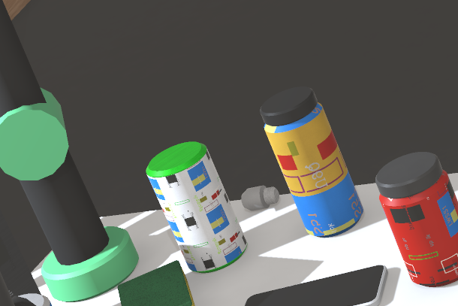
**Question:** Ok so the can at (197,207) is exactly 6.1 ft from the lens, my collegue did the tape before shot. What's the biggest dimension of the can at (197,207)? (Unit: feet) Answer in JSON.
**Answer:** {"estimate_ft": 0.4}

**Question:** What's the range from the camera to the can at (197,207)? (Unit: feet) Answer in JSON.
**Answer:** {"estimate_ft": 6.1}

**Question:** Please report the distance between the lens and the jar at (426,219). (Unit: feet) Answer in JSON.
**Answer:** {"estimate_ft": 5.4}

